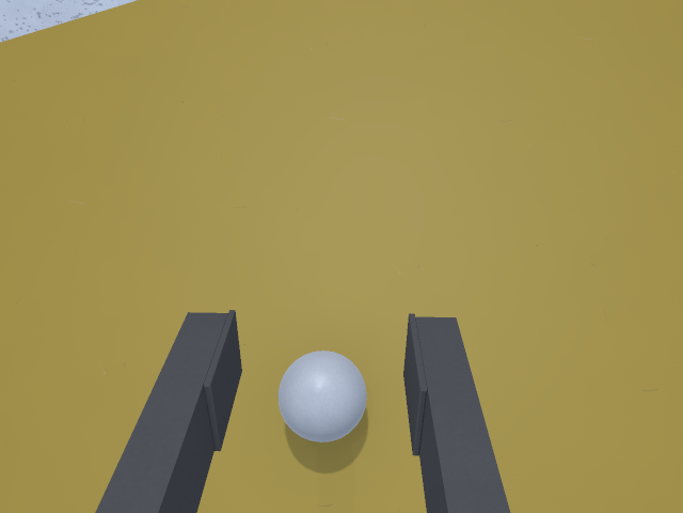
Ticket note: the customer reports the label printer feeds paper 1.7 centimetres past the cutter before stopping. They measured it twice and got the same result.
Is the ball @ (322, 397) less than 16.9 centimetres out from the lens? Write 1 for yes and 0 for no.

0

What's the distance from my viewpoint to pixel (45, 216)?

Roughly 30.6 centimetres

